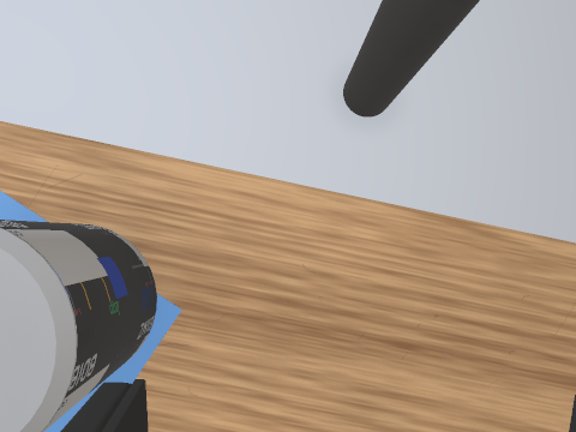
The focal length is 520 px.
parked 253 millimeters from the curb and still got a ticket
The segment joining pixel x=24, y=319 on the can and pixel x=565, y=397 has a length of 252 millimeters.
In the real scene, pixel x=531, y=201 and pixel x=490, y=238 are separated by 771 millimeters, point to point.
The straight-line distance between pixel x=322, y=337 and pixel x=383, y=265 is 48 millimeters.
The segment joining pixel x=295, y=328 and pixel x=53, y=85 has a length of 851 millimeters.
